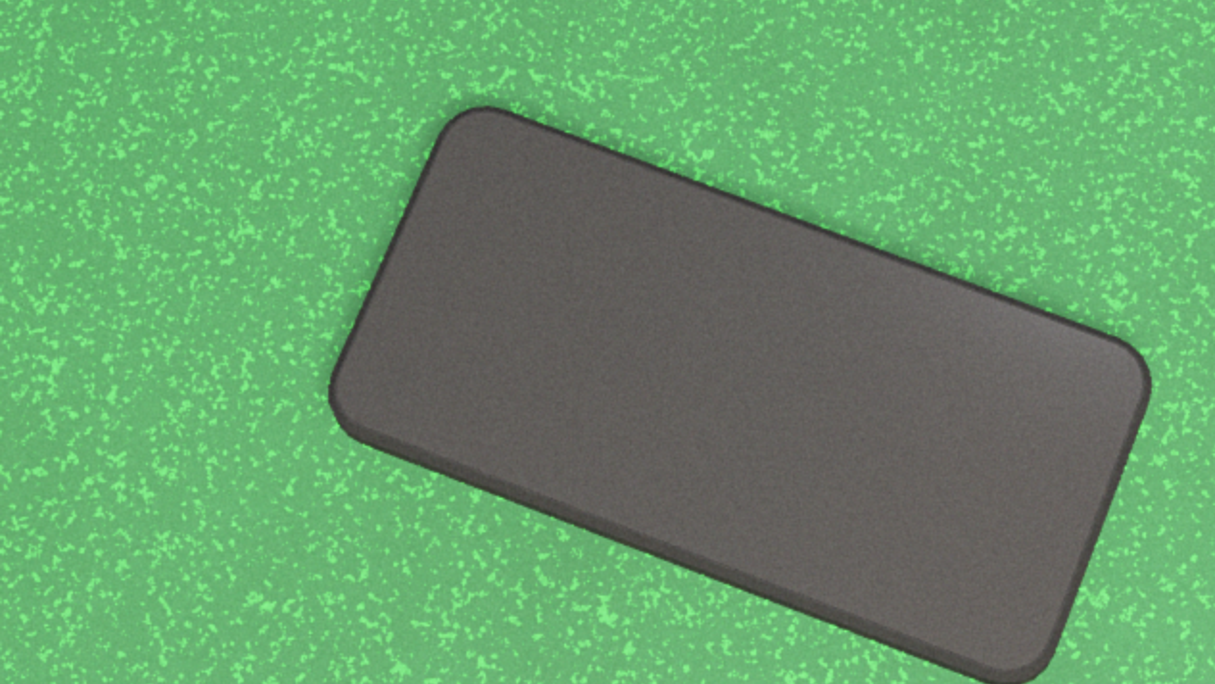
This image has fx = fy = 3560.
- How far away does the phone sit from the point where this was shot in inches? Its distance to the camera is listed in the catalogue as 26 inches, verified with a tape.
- 26 inches.
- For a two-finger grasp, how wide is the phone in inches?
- 2.7 inches.
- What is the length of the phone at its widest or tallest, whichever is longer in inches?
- 5.7 inches.
